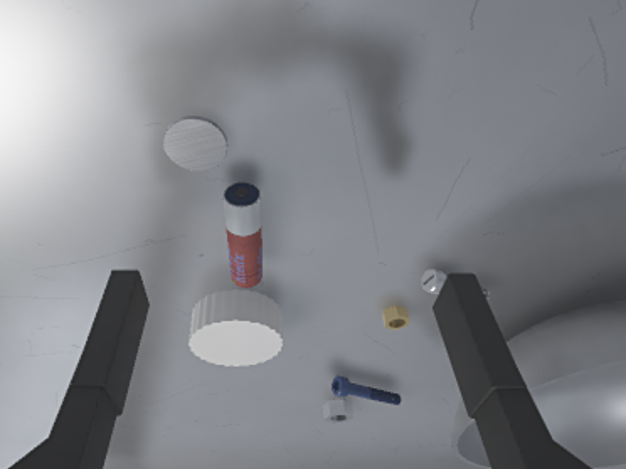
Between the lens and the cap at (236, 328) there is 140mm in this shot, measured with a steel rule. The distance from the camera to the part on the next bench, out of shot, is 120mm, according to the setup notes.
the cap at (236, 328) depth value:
140mm
